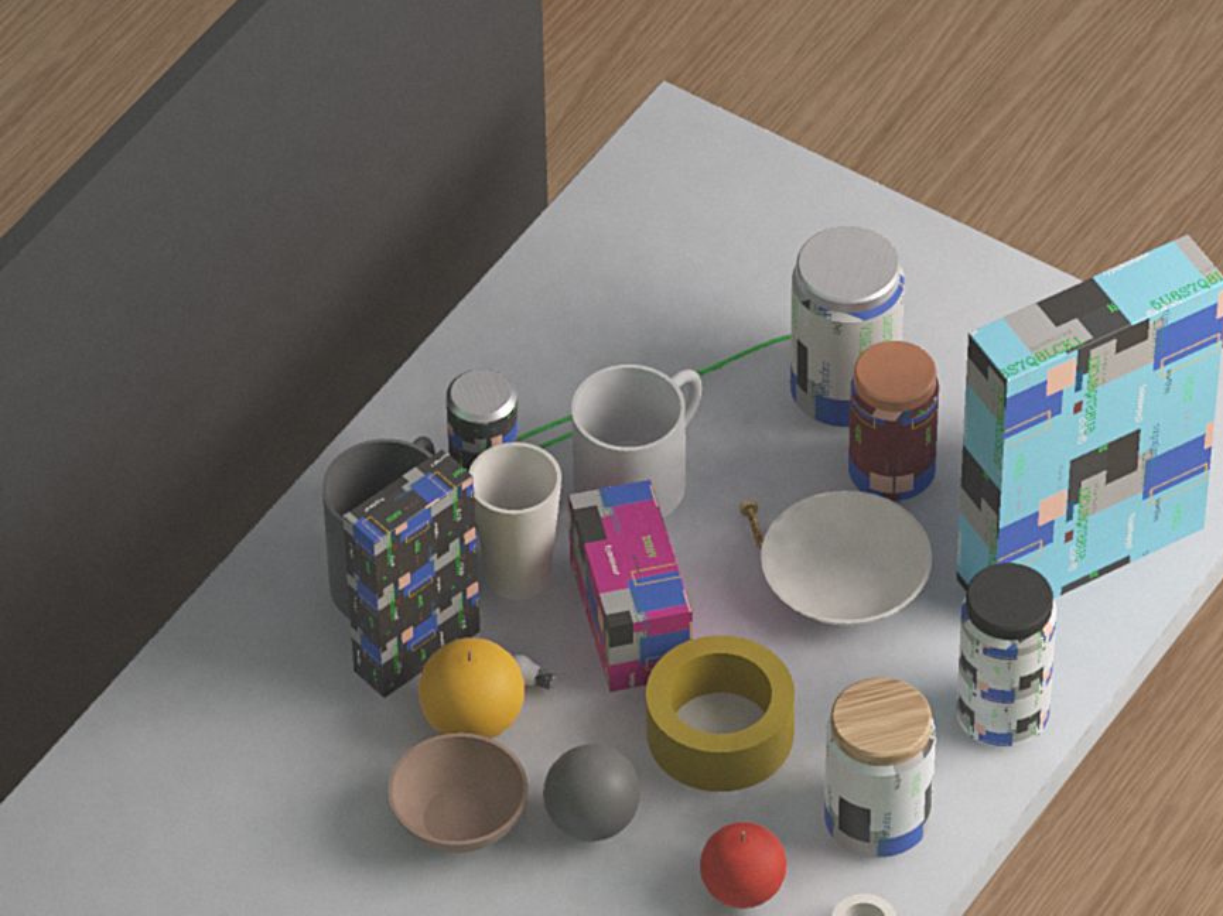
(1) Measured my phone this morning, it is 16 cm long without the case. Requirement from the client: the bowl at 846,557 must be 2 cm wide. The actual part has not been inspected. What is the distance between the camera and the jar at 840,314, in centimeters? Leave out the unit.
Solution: 471
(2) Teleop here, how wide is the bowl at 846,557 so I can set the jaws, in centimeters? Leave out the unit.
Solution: 13
